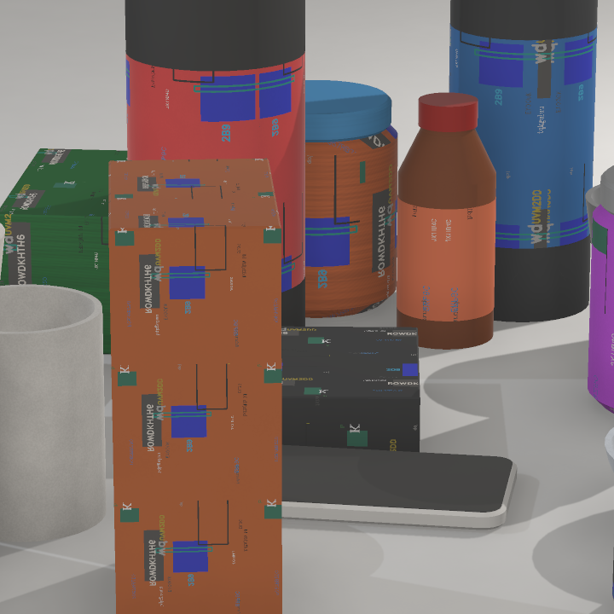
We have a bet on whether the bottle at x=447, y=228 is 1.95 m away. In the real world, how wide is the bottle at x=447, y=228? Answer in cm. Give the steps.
Depth ≈ 158.5 cm
Edge pixels: (397, 220), (494, 221)
Size in pixels = √((494 - 397)² + (221 - 220)²) = 97 px
Focal length ≈ 3140 px
Actual size = depth × size in pixels / focal length = 158.5 × 97 / 3140 = 4.9 cm
